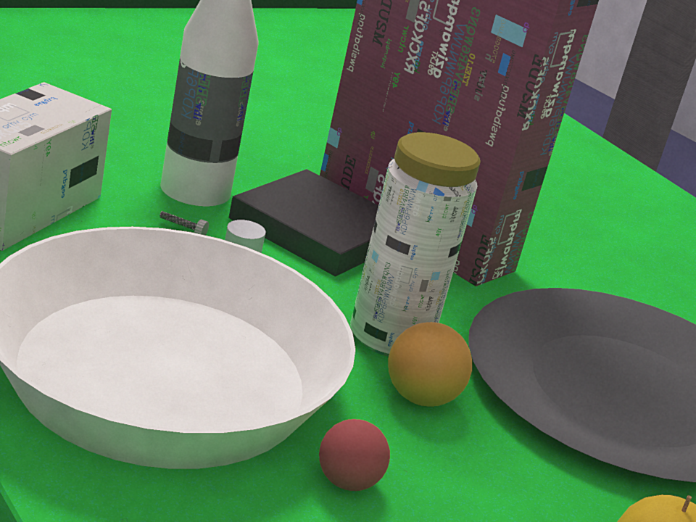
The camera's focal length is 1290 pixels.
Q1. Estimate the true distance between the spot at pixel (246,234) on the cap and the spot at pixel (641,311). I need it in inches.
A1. Around 12.7 inches

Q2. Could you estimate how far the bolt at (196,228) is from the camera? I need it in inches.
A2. Around 39.9 inches

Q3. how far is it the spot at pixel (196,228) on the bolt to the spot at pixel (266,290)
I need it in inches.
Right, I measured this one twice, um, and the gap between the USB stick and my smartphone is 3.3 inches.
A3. Around 4.9 inches

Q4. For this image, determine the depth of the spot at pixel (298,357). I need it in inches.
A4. Around 34.8 inches

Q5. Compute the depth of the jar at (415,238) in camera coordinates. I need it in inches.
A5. Around 34.4 inches

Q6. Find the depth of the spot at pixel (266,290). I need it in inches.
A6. Around 36.1 inches

